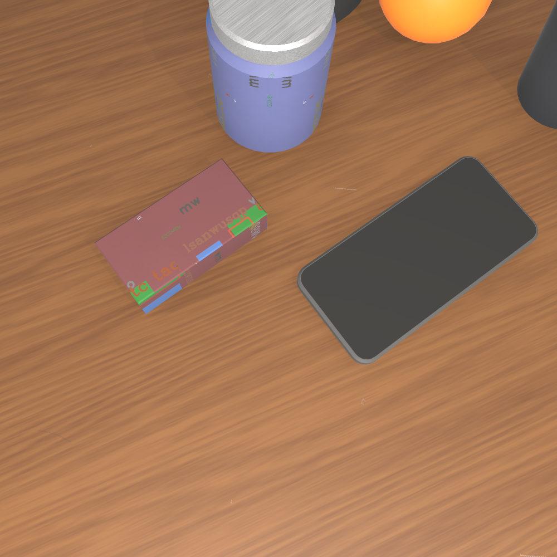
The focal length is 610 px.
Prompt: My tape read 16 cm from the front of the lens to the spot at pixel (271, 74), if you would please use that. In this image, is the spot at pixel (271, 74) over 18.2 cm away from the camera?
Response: no

